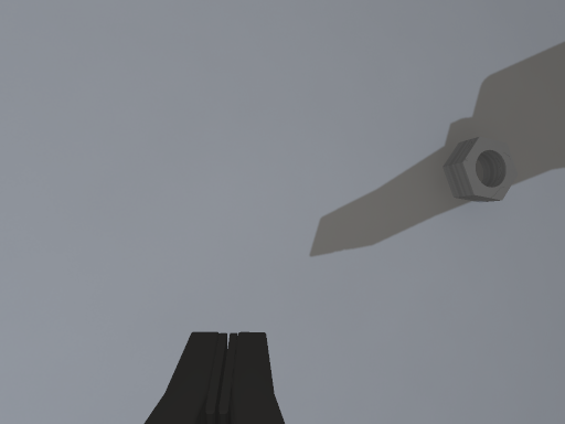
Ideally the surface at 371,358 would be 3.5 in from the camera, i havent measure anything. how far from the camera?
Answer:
7.2 in
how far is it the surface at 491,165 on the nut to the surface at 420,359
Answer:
3.7 in
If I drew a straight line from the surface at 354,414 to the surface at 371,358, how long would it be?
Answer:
0.9 in
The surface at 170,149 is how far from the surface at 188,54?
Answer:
1.5 in
